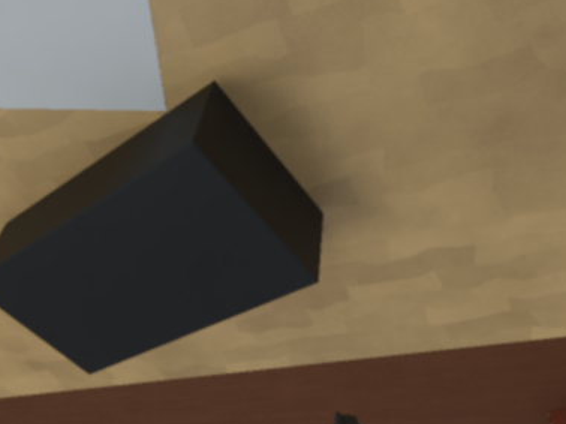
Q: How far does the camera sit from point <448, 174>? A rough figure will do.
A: 24 cm
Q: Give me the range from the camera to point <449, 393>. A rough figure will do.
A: 143 cm
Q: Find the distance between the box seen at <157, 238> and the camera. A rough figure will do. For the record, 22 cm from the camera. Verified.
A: 22 cm
